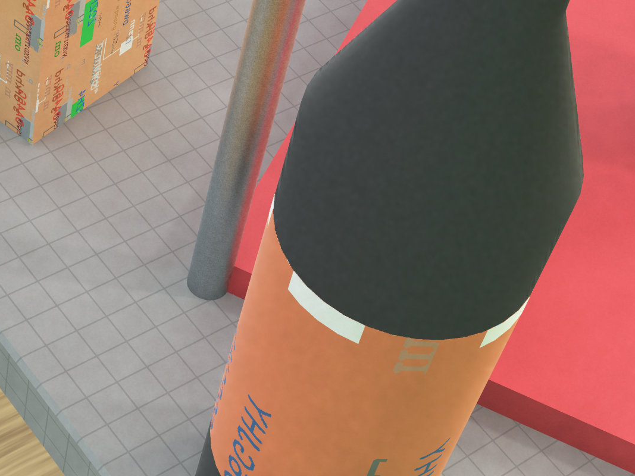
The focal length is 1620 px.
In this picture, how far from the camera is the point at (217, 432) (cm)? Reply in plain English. The distance between the lens and the point at (217, 432) is 51 centimeters.
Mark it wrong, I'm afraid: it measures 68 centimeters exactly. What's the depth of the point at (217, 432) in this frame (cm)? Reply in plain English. The camera sees the point at (217, 432) at a depth of 68 centimeters.
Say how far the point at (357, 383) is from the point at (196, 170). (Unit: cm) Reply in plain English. The vector from the point at (357, 383) to the point at (196, 170) has a length of 30 centimeters.
